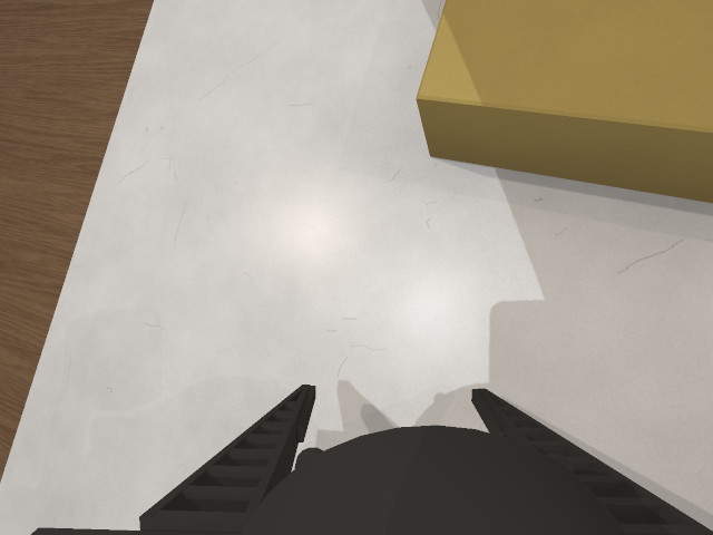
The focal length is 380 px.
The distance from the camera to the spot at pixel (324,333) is 15.6 cm.
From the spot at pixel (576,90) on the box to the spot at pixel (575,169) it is 3.5 cm.
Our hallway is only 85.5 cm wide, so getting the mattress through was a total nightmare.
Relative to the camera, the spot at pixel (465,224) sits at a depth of 14.6 cm.
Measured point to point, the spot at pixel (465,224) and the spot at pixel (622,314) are 6 cm apart.
